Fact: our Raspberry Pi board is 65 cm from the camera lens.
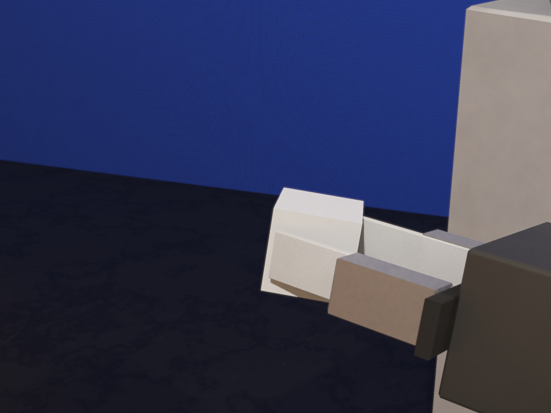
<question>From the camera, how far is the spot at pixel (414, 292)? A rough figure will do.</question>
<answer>31 cm</answer>
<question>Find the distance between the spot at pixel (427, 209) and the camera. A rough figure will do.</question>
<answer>304 cm</answer>
